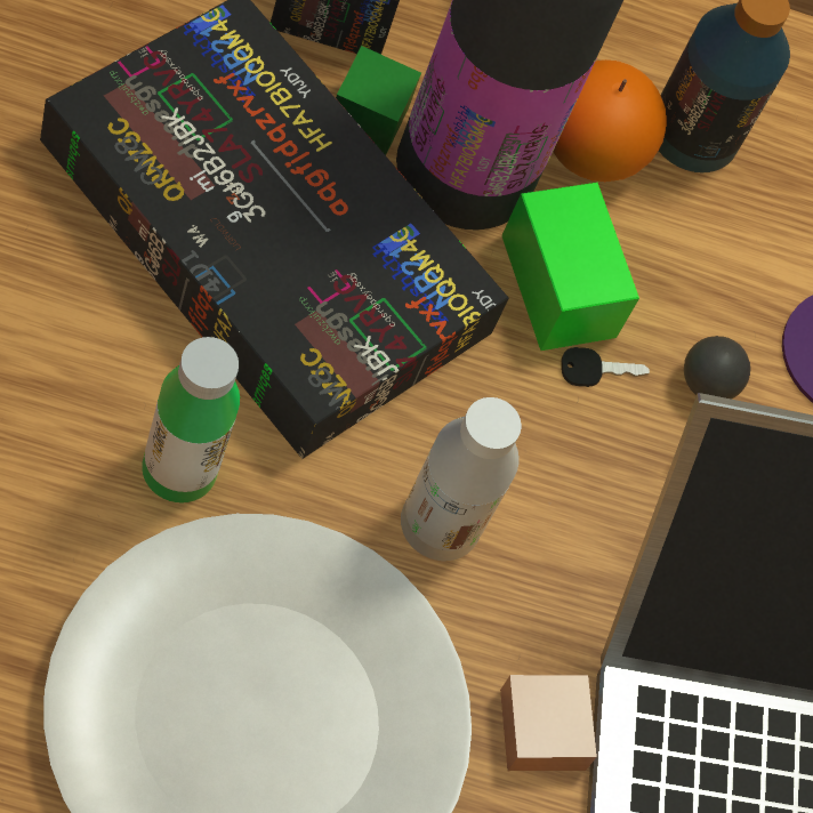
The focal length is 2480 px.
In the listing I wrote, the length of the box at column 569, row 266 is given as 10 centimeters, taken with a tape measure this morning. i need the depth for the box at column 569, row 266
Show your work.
Real span ≈ 10.0 cm (given)
Endpoints: (544, 190), (595, 341)
Span in the image = √((595 - 544)² + (341 - 190)²) = 159 px
Depth = focal length × real span / span in the image = 2480 × 10.0 / 159 = 156.0 cm
